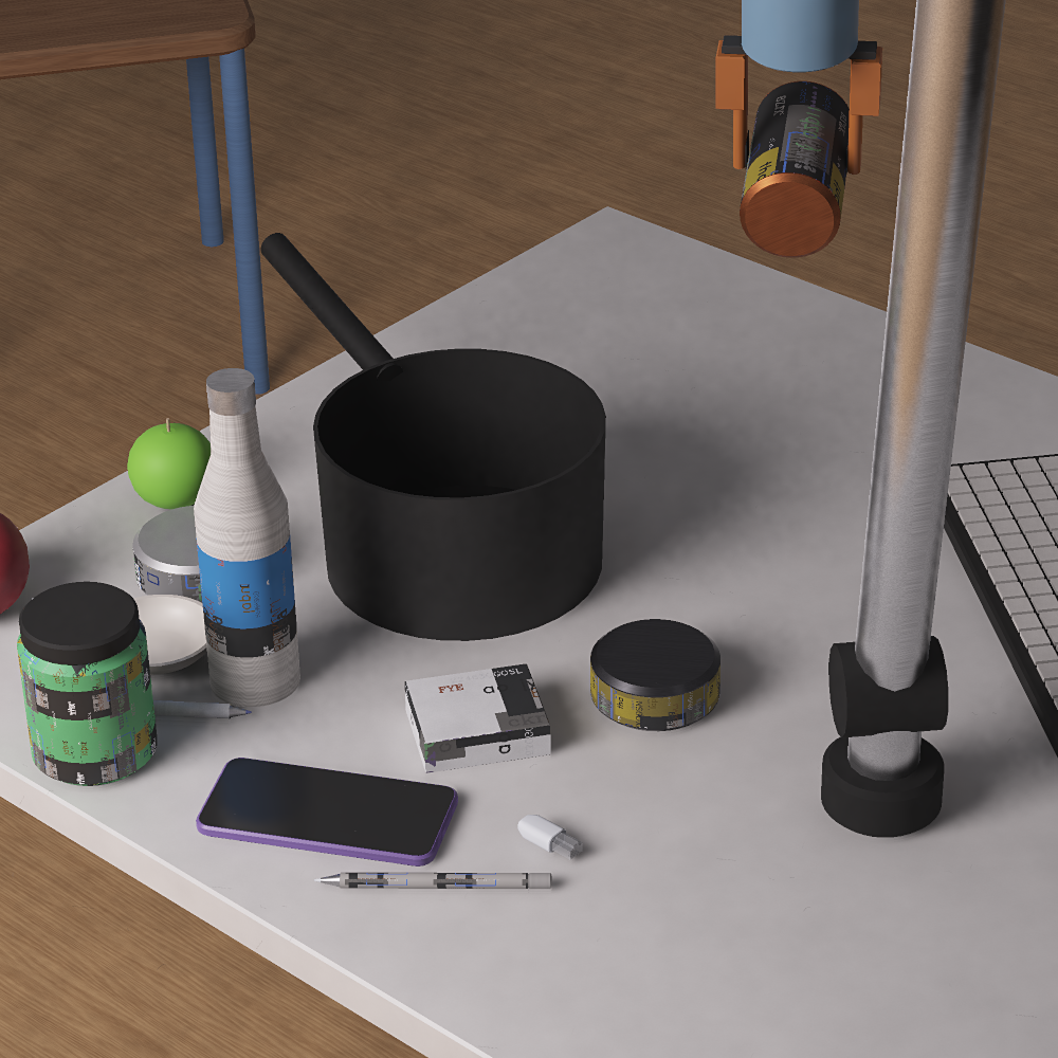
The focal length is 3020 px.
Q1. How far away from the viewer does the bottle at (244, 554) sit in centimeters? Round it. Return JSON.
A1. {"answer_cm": 192}

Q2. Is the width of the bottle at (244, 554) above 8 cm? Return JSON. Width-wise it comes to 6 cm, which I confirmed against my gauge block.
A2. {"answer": false}

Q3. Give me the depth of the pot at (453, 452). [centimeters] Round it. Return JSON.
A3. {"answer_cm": 221}

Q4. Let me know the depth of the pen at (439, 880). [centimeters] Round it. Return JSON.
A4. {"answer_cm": 184}

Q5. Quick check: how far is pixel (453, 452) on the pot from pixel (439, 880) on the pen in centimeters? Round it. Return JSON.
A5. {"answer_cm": 46}

